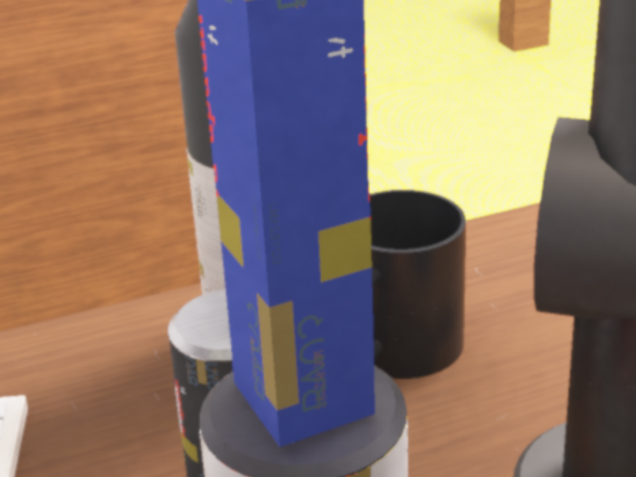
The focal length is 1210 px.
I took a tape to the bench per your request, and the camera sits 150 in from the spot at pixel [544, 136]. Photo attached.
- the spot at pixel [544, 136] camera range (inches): 150
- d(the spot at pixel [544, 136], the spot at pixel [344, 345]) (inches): 133.5
